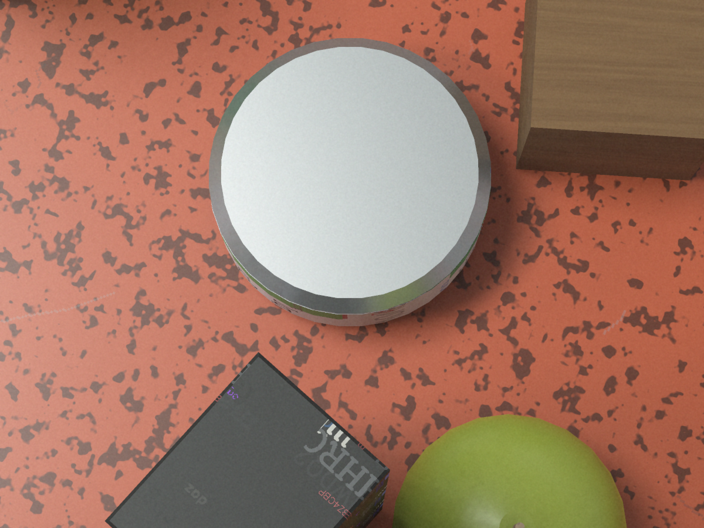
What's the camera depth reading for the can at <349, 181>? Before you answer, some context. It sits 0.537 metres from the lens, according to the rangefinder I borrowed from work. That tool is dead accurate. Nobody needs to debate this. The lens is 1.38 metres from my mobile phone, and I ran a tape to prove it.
0.537 metres
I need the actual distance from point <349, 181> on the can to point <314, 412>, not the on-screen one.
0.166 metres
